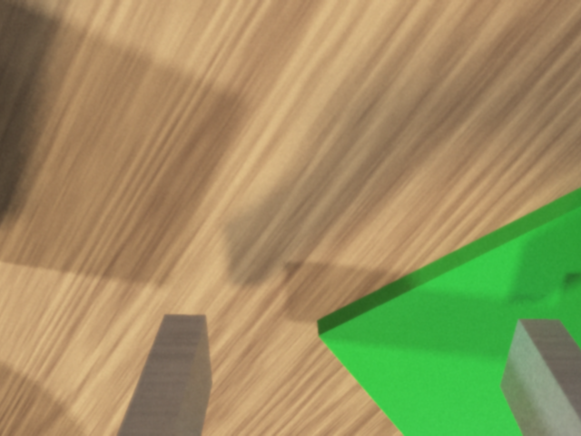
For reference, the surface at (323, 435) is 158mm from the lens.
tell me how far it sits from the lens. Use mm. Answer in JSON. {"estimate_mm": 158}
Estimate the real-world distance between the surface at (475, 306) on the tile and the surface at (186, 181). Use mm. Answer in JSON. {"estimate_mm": 78}
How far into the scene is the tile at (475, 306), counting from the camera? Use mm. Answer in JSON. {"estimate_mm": 123}
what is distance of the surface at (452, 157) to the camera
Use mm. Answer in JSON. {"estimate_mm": 109}
